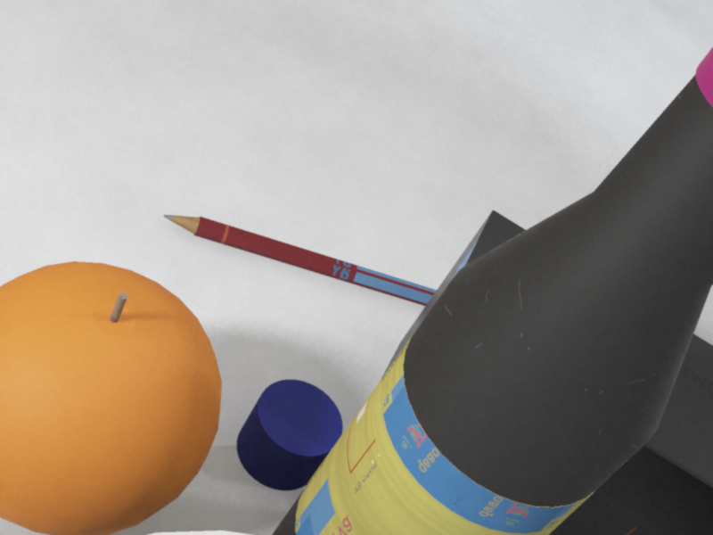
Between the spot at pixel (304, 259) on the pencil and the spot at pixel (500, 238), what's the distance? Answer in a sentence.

I'd say 9.8 cm.

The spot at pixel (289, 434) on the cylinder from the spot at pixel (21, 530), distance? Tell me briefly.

approx 8.9 cm

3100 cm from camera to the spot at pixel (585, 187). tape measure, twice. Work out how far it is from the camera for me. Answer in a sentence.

About 57.1 cm, going by the photo. Is 3100 cm a typo?

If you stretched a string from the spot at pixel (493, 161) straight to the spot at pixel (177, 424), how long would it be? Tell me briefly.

About 31.5 cm apart.

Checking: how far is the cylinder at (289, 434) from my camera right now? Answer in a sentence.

It's roughly 34.2 cm from the lens.

